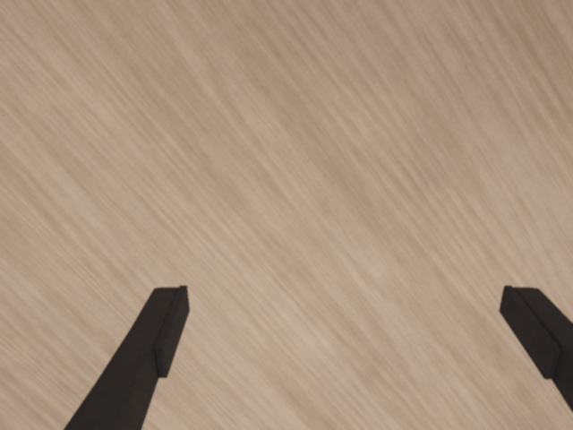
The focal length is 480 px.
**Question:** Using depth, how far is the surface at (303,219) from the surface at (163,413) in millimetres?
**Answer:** 84 millimetres

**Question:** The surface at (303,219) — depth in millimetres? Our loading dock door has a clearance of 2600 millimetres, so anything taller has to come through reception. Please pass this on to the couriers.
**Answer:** 133 millimetres

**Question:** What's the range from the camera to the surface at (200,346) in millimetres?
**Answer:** 150 millimetres

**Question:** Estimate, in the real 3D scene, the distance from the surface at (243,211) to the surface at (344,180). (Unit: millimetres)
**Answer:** 29 millimetres

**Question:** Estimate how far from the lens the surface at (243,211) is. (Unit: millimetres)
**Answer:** 133 millimetres

